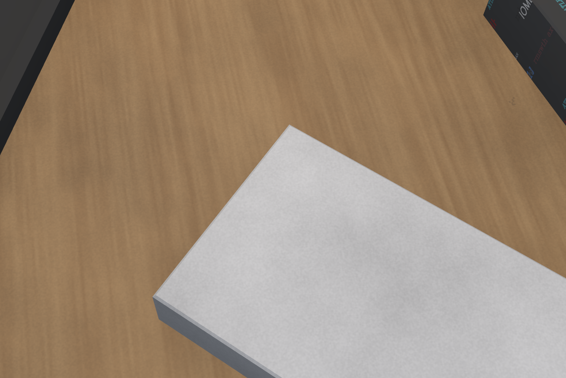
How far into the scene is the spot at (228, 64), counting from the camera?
about 298mm
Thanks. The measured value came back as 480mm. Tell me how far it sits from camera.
480mm
